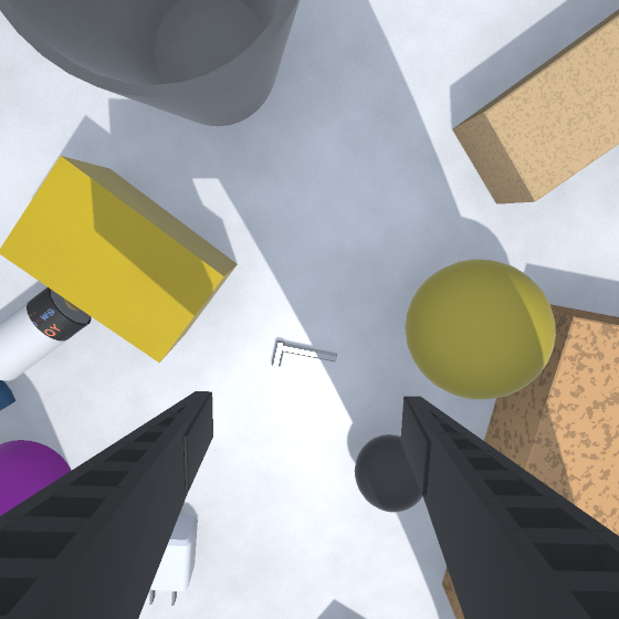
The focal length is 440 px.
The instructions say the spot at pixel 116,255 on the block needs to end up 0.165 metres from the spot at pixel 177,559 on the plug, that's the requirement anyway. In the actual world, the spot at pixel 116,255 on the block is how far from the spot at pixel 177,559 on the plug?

My estimate is 0.171 metres.

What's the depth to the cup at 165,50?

It's about 0.208 metres away.

